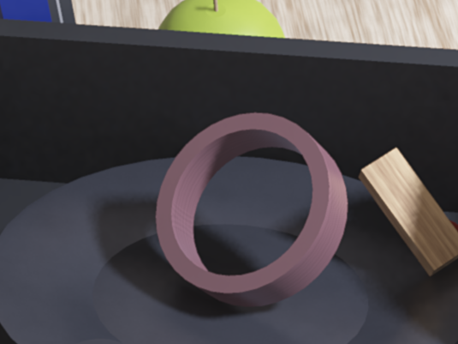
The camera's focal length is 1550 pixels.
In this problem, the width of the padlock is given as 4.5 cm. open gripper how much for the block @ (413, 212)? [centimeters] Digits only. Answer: 2.4
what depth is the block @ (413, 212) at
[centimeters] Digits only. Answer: 78.3
